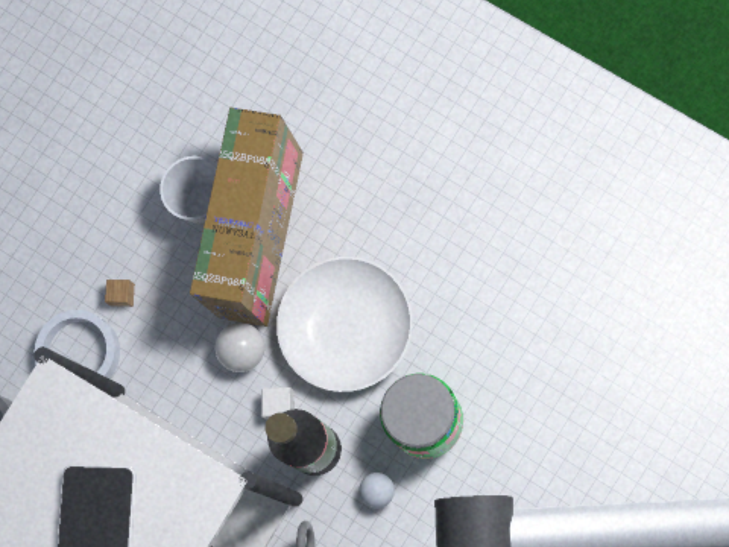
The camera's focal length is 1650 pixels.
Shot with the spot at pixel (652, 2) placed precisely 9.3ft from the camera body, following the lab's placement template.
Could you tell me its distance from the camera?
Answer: 9.3ft
